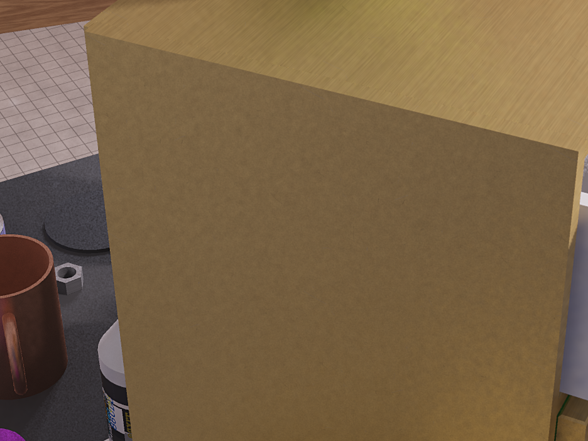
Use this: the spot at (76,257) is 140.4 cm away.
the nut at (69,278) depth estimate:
135.4 cm.
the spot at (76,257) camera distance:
140.4 cm.
